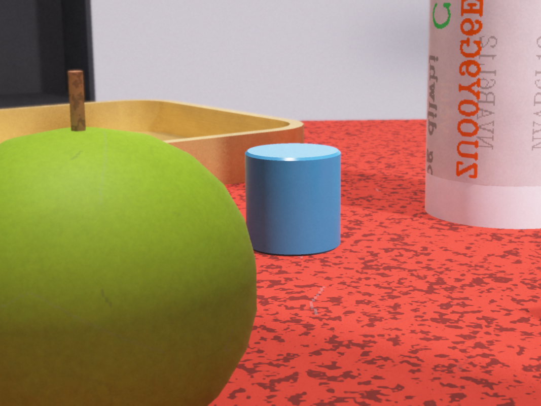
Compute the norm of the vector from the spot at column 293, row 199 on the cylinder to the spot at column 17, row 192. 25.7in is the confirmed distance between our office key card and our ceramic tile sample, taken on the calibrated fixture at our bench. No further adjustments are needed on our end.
Approximately 6in
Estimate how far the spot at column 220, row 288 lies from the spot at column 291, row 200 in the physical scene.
Approximately 5.5in
